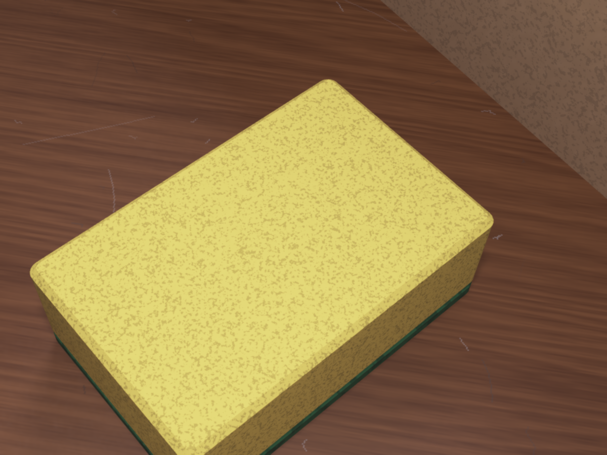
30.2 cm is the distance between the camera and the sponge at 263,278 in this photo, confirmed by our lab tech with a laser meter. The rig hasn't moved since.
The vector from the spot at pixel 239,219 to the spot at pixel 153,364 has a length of 5.9 cm.
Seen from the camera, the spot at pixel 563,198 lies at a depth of 38.5 cm.
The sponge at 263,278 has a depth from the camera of 30.2 cm.
